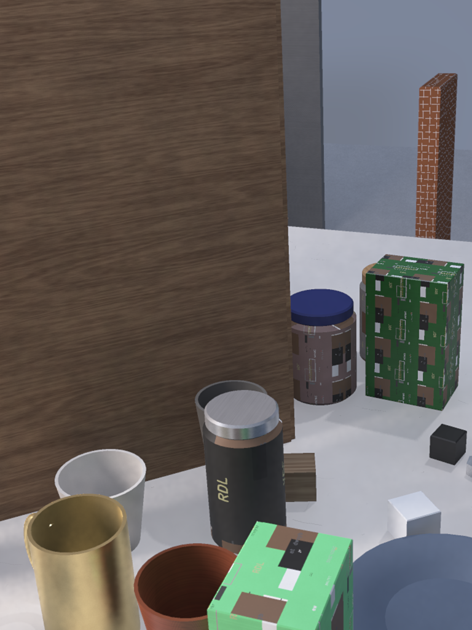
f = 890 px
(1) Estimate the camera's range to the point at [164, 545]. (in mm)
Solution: 851 mm.
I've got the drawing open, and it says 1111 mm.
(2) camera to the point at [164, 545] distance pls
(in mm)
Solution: 1111 mm.
